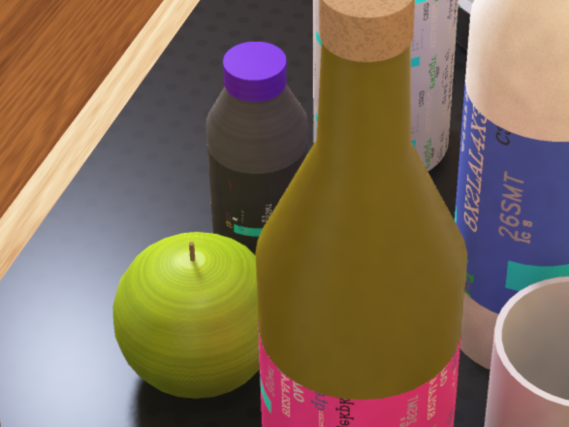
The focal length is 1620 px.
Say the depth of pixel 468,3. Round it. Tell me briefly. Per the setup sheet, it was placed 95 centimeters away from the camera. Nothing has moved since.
Measured from the camera, pixel 468,3 is 95 centimeters away.

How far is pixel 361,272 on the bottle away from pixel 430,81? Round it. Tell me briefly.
Measured point to point, pixel 361,272 on the bottle and pixel 430,81 are 31 centimeters apart.

